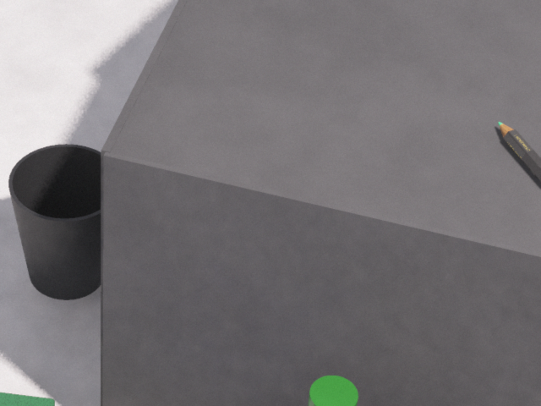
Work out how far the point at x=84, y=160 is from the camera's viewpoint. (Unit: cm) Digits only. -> 131.2
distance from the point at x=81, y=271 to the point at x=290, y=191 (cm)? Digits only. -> 32.8
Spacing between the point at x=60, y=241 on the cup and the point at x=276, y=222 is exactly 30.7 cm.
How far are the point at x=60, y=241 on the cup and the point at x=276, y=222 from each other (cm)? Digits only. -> 30.7
